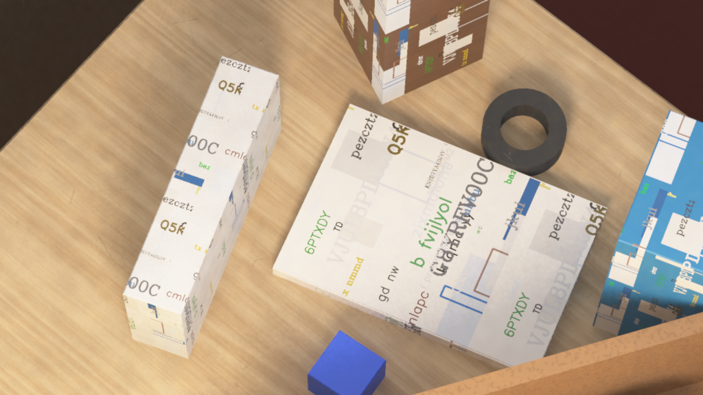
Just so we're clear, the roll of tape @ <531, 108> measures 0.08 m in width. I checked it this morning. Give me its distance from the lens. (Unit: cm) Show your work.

True span = 8.0 cm (as stated)
Opposite edges: (484, 113), (563, 145)
Apparent span = √((563 − 484)² + (145 − 113)²) = 85 px
Focal length ≈ 2750 px
Distance from the camera = focal length × true span ÷ apparent span = 2750 × 8.0 ÷ 85 = 258.8 cm
